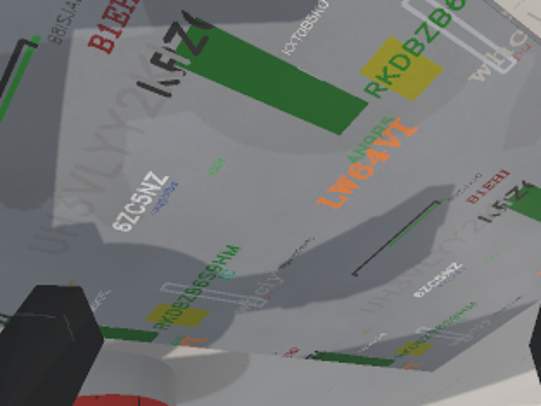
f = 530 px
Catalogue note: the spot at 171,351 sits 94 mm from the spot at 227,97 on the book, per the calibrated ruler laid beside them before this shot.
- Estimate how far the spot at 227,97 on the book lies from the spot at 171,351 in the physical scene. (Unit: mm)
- 94 mm
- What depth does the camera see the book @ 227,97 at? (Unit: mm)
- The depth is 81 mm.
